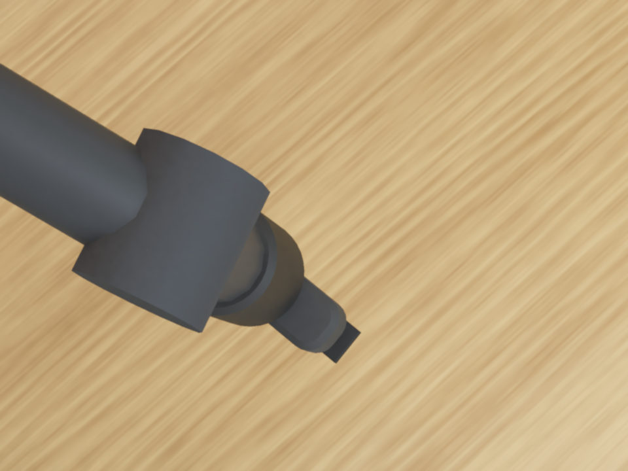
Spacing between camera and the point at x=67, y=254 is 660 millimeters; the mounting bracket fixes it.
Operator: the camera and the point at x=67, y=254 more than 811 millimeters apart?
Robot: no
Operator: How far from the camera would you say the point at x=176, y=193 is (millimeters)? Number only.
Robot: 362
